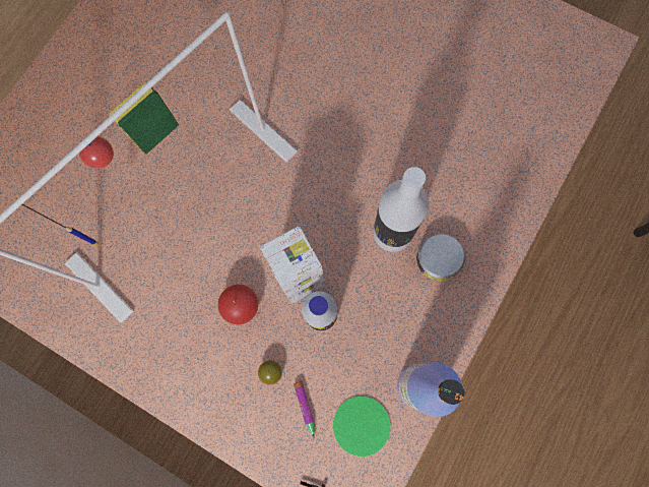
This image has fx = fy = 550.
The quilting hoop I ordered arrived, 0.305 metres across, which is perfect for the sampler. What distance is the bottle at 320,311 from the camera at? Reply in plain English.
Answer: Around 0.858 metres.
